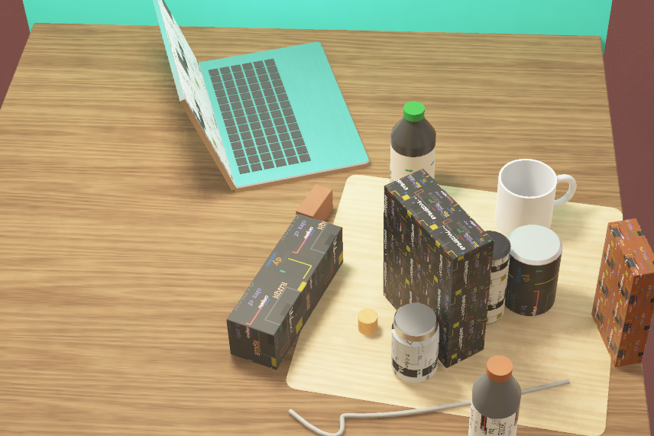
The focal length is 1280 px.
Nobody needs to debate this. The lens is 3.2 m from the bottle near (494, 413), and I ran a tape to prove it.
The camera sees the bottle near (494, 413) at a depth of 3.2 m.
